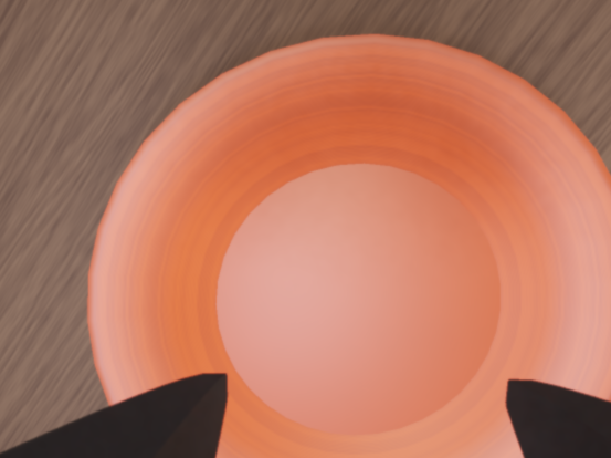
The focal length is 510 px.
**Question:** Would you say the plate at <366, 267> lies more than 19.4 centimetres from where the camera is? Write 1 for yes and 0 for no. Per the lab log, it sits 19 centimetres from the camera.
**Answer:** 0

